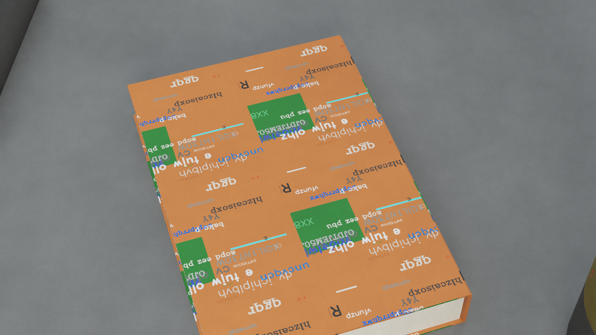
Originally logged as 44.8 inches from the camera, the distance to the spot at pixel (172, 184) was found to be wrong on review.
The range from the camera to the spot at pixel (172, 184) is 20.5 inches.
